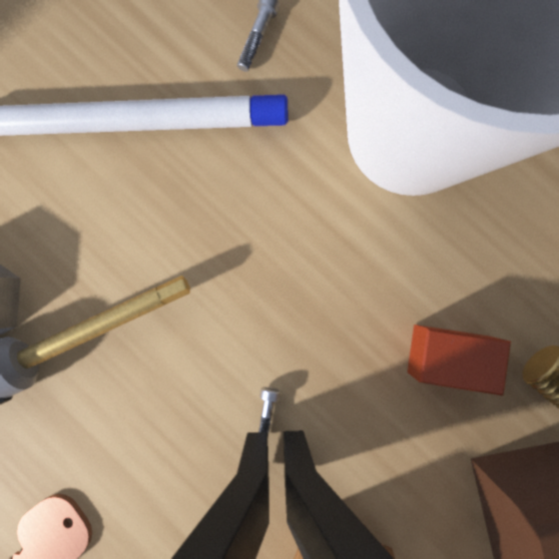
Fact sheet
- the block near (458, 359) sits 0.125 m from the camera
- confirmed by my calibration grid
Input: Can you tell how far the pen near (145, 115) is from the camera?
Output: About 0.141 m
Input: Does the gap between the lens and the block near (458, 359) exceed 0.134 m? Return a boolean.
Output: False
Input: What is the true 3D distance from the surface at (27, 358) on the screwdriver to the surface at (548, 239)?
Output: About 0.17 m
